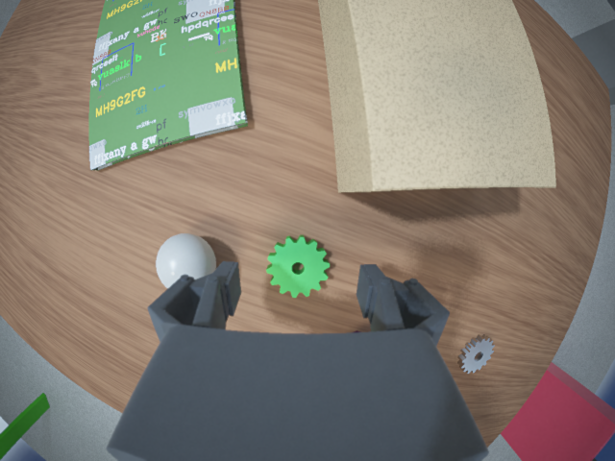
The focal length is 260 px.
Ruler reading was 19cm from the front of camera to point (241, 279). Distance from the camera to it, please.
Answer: 19cm
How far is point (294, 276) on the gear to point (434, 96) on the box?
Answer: 14.1cm
